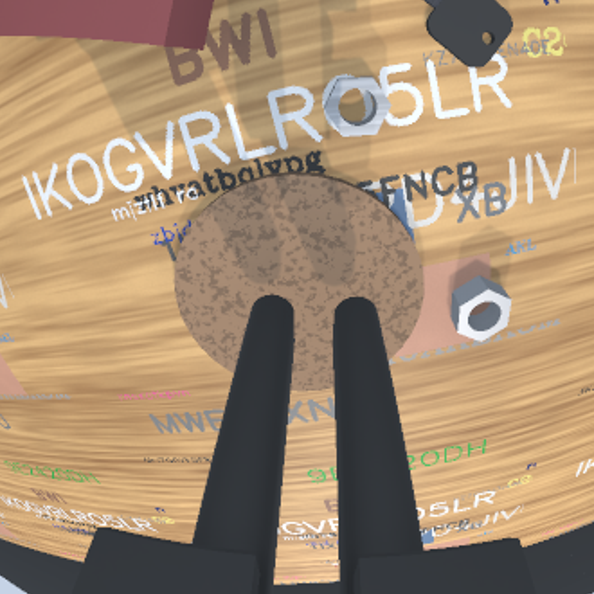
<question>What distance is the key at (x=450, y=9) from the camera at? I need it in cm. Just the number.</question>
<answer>9</answer>
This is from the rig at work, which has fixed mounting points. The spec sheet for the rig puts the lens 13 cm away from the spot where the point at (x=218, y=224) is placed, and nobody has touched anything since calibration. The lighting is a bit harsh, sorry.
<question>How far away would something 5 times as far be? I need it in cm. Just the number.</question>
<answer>65</answer>
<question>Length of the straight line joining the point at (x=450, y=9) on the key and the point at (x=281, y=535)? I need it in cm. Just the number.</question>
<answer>30</answer>
